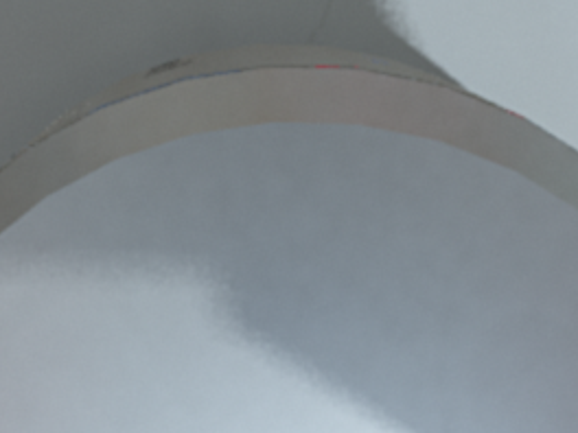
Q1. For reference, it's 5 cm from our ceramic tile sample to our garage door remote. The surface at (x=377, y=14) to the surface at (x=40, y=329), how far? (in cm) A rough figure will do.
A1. approx. 5 cm

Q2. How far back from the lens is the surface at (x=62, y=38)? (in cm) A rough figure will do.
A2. approx. 11 cm

